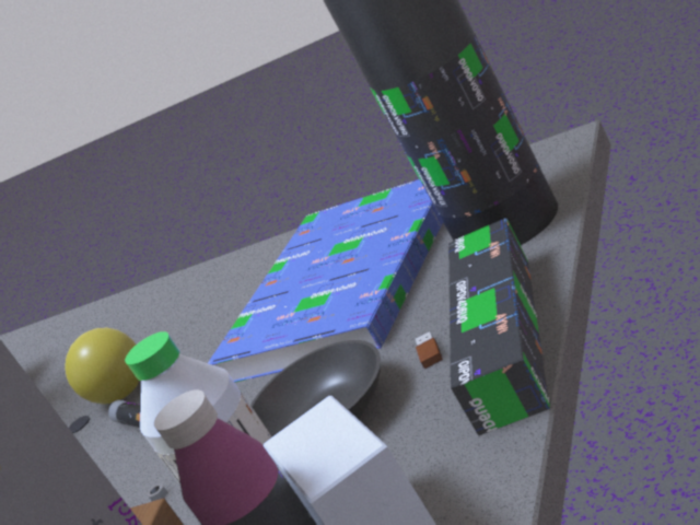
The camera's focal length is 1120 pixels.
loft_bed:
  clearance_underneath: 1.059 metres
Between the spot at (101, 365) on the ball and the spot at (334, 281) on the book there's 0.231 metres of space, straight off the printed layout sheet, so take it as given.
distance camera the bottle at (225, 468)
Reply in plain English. In camera coordinates, the bottle at (225, 468) has a depth of 0.612 metres.
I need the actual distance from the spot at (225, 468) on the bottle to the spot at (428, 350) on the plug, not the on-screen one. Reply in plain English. Straight-line distance, the spot at (225, 468) on the bottle to the spot at (428, 350) on the plug: 0.271 metres.
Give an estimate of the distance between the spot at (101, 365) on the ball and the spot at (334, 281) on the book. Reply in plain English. Straight-line distance, the spot at (101, 365) on the ball to the spot at (334, 281) on the book: 0.231 metres.
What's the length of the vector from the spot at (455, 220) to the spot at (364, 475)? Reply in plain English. Straight-line distance, the spot at (455, 220) to the spot at (364, 475): 0.355 metres.
